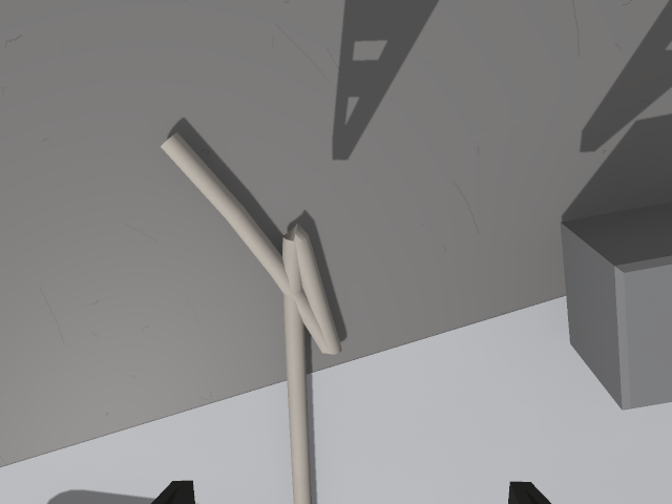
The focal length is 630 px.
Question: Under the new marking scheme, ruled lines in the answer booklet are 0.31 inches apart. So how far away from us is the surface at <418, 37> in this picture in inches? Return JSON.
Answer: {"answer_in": 7}

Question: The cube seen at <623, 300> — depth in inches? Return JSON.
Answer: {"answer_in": 6}

